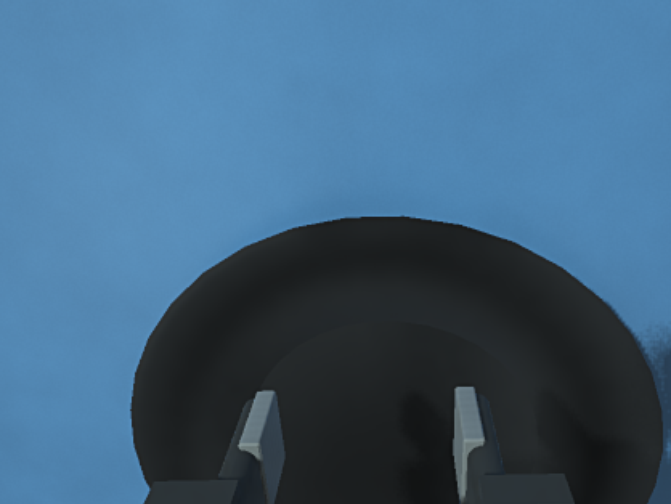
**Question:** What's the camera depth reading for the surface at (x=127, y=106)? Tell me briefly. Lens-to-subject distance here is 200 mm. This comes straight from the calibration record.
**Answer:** The stated value is 200 mm.

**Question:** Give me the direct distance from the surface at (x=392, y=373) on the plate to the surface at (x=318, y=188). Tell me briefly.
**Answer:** I get 74 mm.

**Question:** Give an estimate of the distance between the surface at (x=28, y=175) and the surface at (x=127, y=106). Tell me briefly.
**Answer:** It comes to 46 mm.

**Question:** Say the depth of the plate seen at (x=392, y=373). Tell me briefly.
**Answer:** That's 219 mm.

